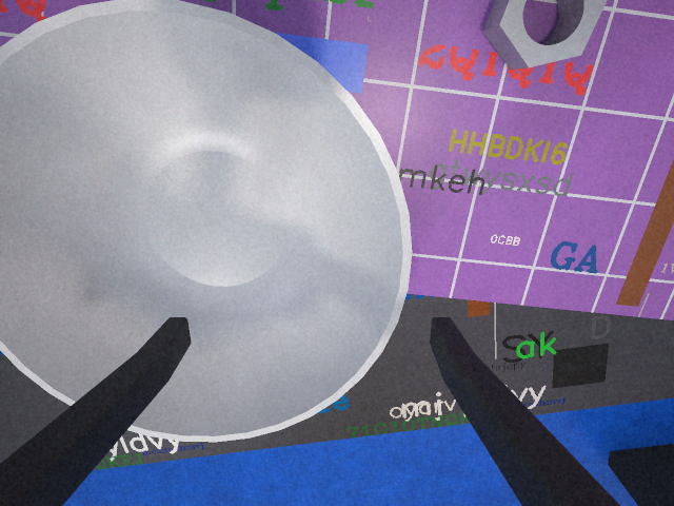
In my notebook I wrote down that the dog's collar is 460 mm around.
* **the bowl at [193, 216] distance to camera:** 182 mm
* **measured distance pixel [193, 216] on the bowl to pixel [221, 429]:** 89 mm
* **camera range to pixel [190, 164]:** 174 mm
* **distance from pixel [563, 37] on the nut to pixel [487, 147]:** 46 mm
